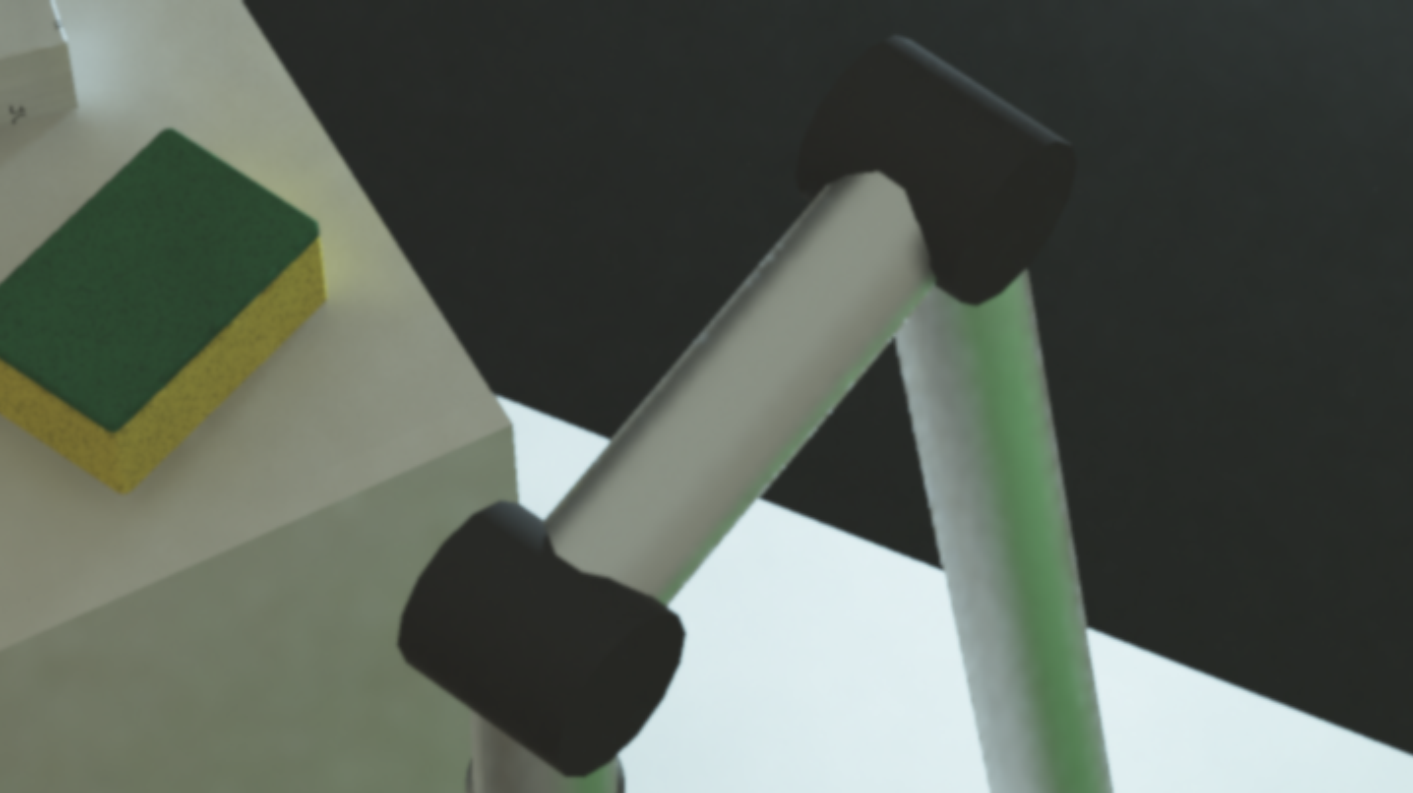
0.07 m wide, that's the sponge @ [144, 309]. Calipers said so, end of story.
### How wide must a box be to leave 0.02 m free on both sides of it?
0.11 m.

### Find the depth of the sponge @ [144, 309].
1.92 m.

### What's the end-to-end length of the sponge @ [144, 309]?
0.1 m.

